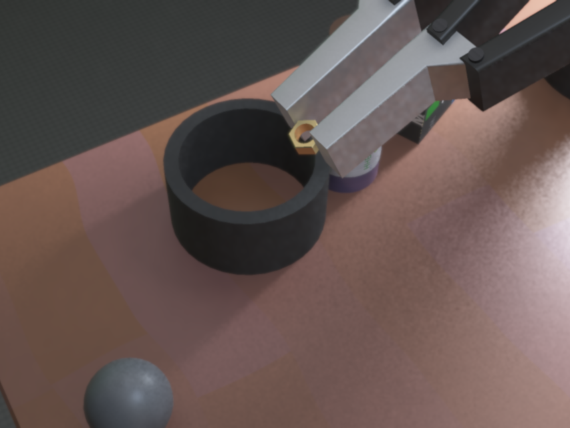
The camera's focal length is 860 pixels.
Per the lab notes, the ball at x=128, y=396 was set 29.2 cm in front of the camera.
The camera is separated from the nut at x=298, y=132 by 20.2 cm.
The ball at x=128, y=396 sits 29.2 cm from the camera.
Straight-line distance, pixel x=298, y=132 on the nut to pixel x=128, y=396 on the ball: 13.3 cm.
